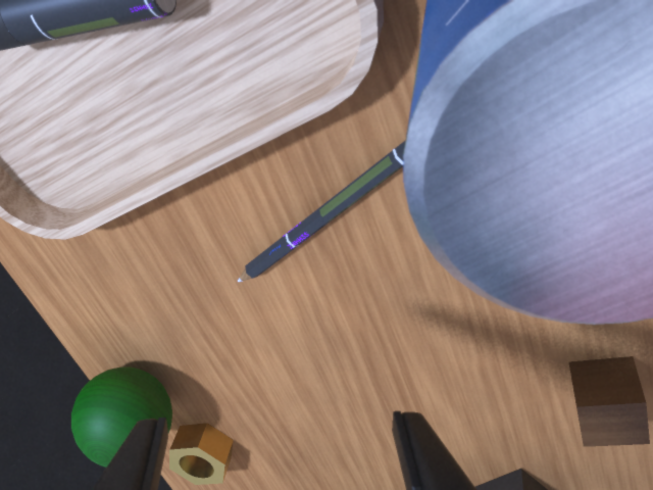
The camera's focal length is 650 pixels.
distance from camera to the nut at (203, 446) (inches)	13.8
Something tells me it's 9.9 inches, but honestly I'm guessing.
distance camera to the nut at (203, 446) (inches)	13.8
